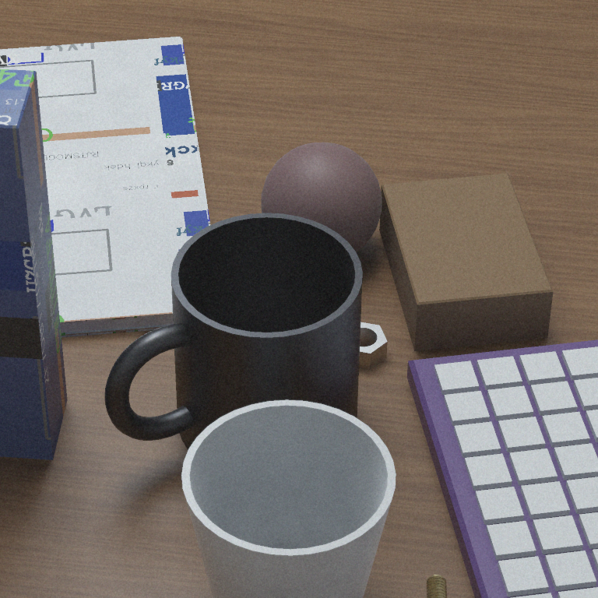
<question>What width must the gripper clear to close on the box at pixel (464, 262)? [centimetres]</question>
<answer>6.9</answer>
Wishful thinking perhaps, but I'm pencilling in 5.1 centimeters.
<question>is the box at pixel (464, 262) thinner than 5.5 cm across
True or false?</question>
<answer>false</answer>
